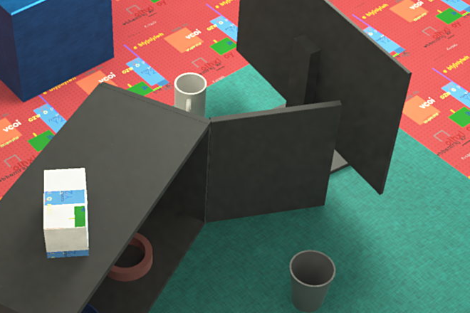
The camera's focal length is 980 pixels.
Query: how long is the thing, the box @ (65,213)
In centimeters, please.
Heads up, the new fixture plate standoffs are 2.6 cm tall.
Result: 14
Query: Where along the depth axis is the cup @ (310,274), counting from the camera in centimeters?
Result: 181
